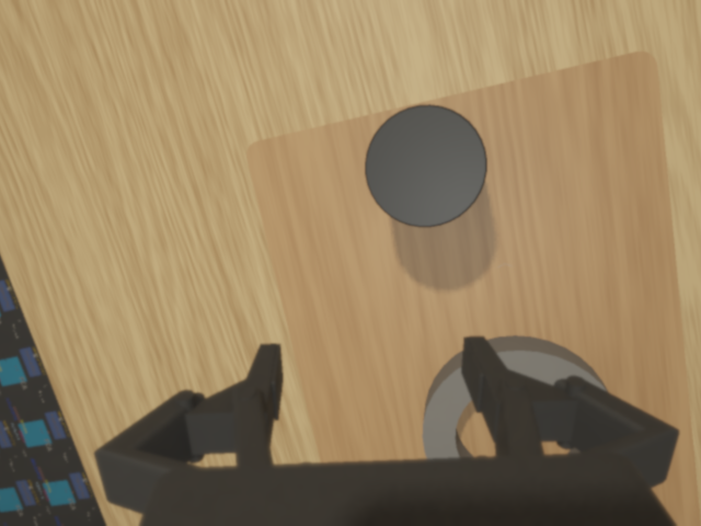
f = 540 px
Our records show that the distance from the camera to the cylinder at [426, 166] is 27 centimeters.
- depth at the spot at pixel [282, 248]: 37 centimeters
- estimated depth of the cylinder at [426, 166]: 27 centimeters
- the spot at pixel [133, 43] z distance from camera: 36 centimeters
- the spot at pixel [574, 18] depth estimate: 31 centimeters
